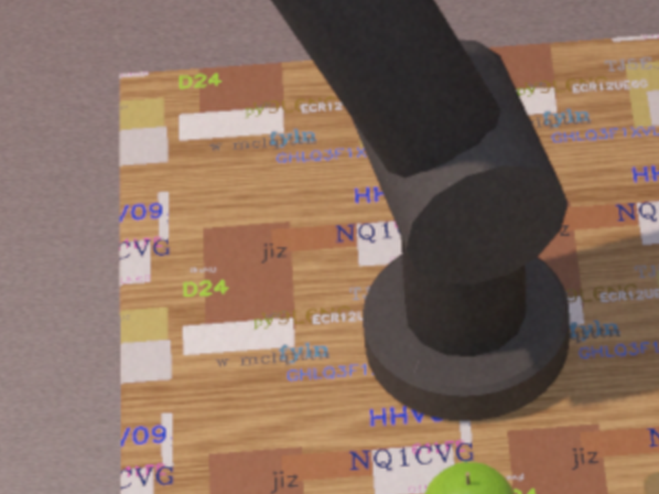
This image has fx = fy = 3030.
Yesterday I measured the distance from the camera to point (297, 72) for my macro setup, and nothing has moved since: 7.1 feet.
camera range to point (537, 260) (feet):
6.5
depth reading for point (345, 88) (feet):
5.7
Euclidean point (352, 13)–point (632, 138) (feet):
1.5
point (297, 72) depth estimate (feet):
7.1
